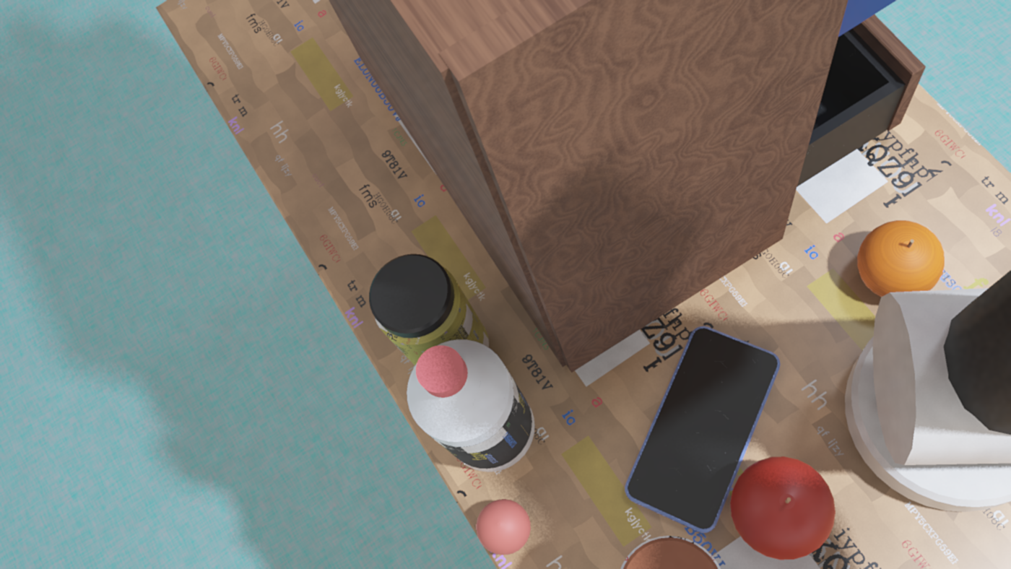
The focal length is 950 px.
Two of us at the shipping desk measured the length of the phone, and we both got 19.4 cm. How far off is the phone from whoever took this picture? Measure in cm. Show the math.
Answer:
Physical size ≈ 19.4 cm (as stated)
Edge pixels: (665, 516), (738, 339)
Apparent size = √((738 - 665)² + (516 - 339)²) = 191 px
Depth = focal length · physical size / apparent size = 950 · 19.4 / 191 = 96.5 cm
